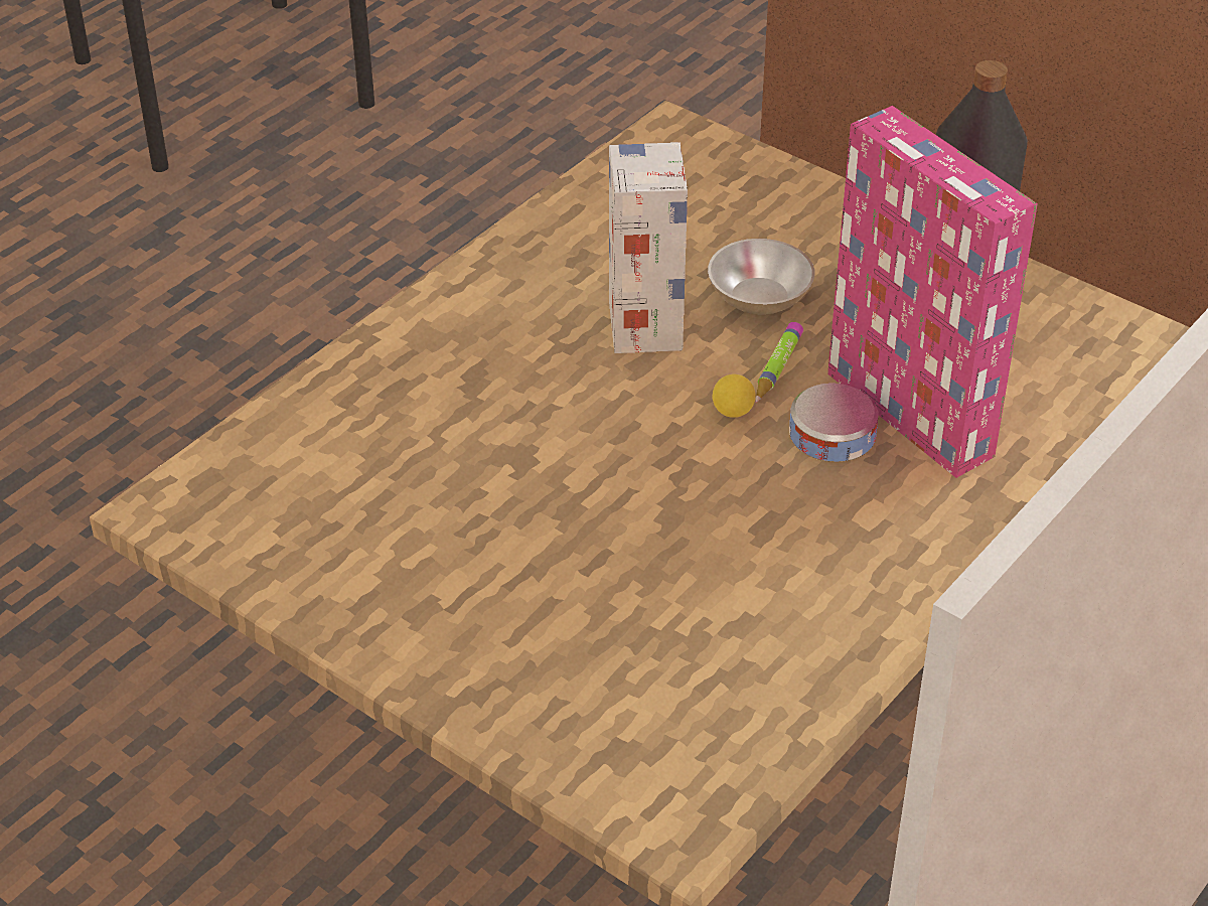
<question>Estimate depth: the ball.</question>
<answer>2.08 metres.</answer>
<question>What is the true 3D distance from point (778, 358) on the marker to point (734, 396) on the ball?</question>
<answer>0.09 metres.</answer>
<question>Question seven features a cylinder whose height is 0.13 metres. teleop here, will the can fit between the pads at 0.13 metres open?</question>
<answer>Yes.</answer>
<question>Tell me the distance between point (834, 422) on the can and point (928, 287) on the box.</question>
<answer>0.17 metres.</answer>
